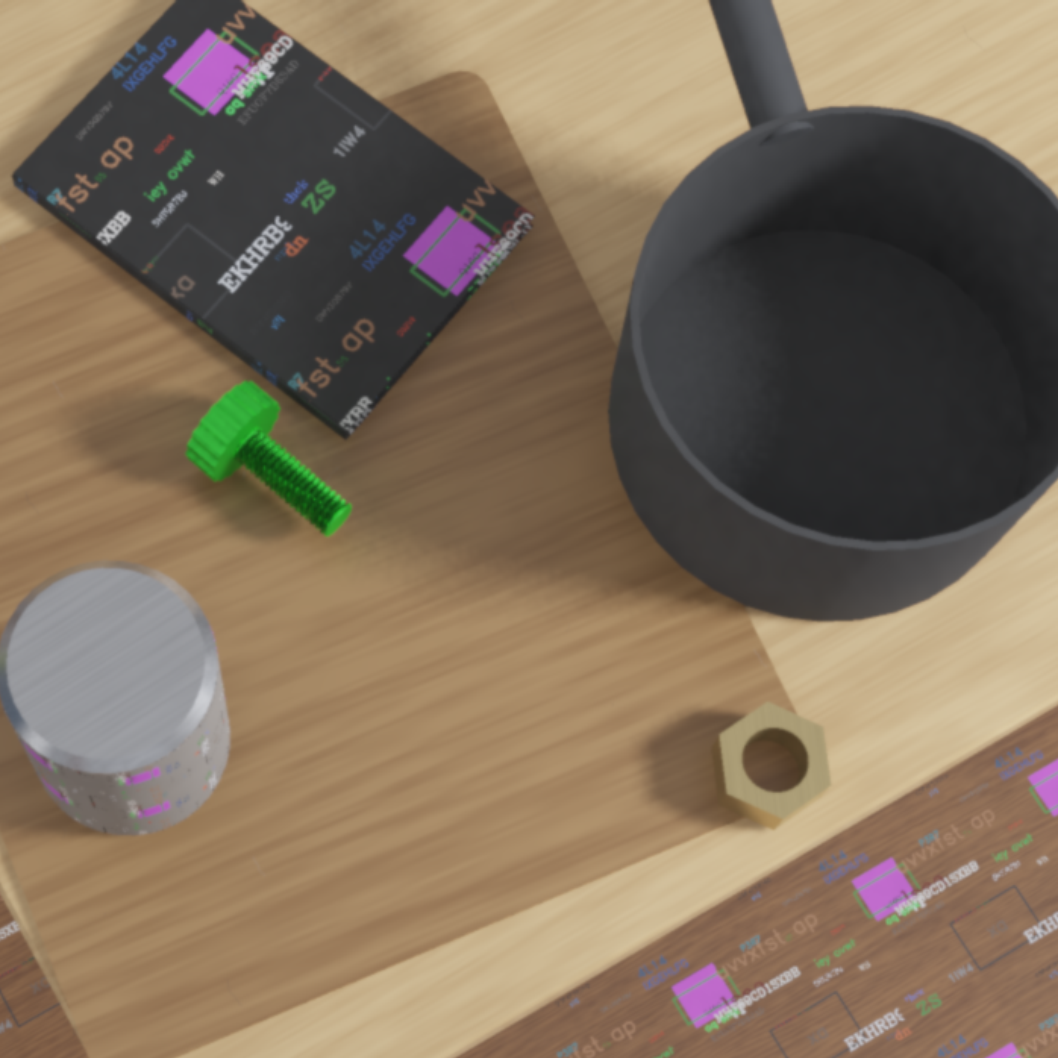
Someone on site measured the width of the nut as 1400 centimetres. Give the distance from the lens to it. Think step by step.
1400 centimetres can't be right, so I'll go by the picture.
Actual size: about 4.7 cm
Endpoints: (719, 801), (822, 729)
Size in the image = sqrt((822 - 719)^2 + (801 - 729)^2) = 126 px
Focal length: about 2420 px
Distance = focal length * actual size / size in the image = 2420 * 4.7 / 126 = 90.3 cm
